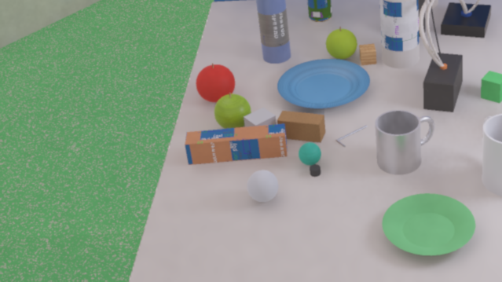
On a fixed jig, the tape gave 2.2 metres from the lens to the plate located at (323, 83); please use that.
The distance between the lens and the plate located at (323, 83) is 2.2 metres.
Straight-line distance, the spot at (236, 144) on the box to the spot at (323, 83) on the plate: 0.4 metres.
